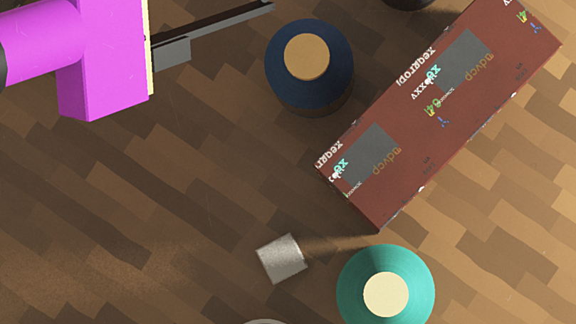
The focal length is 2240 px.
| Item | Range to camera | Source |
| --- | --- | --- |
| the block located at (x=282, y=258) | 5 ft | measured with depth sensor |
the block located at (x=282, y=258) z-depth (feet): 5
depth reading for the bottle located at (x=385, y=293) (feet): 5
